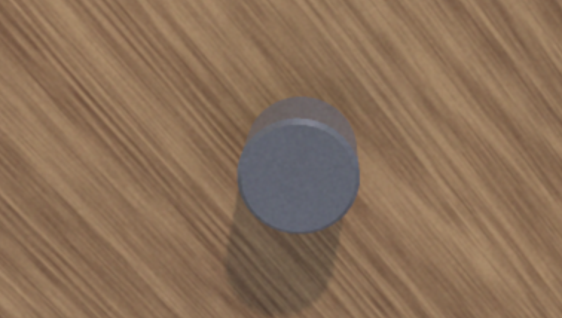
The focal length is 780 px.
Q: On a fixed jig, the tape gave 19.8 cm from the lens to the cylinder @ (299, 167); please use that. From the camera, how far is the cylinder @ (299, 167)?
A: 19.8 cm
